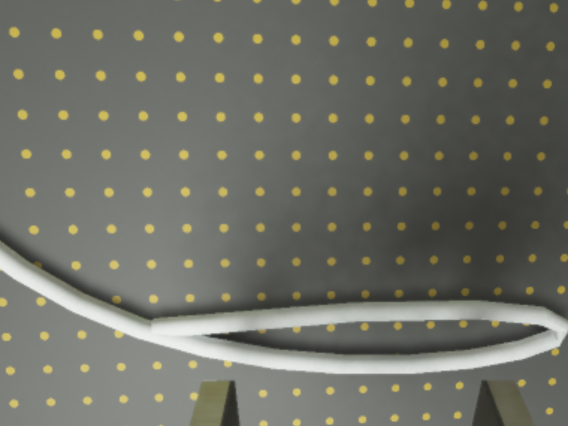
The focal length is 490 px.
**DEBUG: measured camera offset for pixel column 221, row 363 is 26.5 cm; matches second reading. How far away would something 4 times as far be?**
106 cm

